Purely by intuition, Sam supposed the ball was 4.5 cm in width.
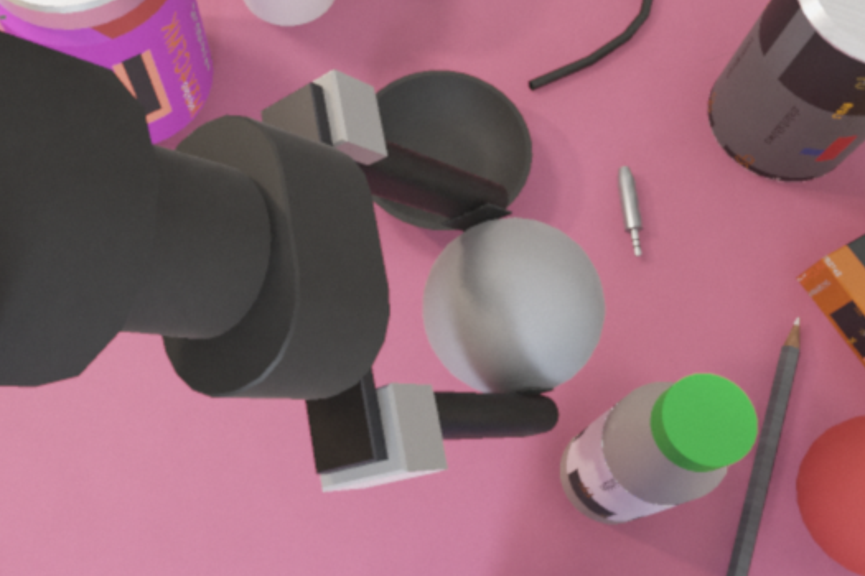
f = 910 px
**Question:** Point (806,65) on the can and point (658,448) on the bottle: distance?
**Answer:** 18.7 cm

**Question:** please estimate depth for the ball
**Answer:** 30.6 cm

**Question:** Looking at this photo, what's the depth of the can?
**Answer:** 38.1 cm

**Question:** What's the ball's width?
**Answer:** 6.3 cm

